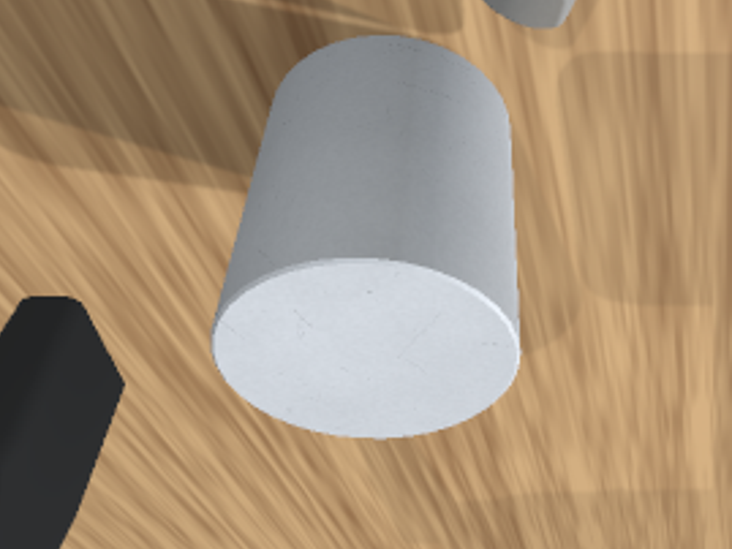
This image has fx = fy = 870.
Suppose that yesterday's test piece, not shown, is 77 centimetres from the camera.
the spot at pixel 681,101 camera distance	13.7 centimetres
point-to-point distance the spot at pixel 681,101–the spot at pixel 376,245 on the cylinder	6.5 centimetres
